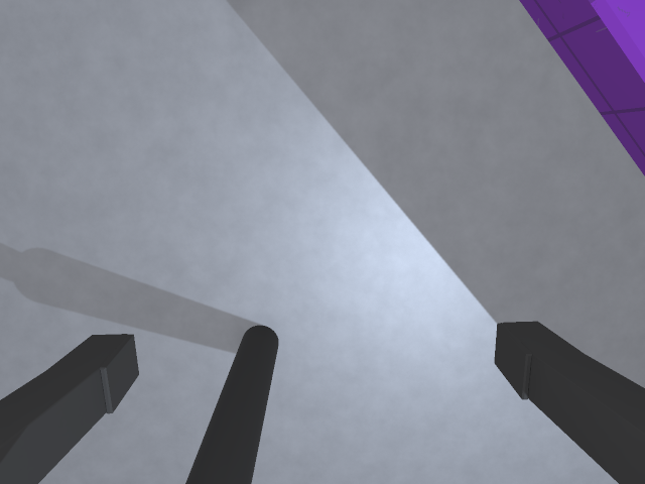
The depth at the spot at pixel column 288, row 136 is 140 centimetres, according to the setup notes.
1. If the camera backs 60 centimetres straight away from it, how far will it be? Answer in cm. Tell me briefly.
Going by the figure you gave, it's 200 centimetres.
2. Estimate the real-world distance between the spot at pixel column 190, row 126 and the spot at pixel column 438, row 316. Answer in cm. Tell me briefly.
Straight line: 98.4 centimetres.
